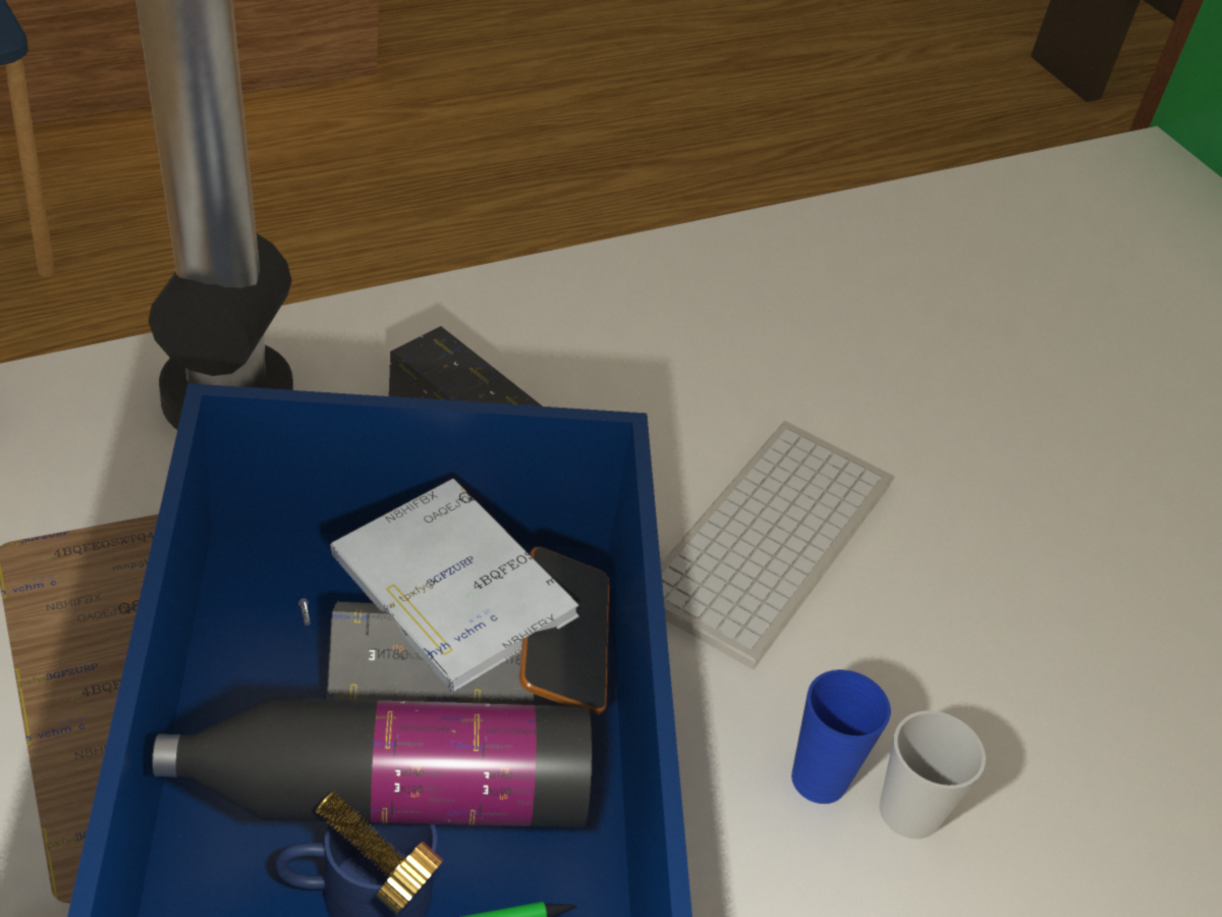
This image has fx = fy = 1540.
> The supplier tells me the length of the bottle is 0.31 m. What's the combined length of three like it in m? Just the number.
0.93
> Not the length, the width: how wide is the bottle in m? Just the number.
0.085
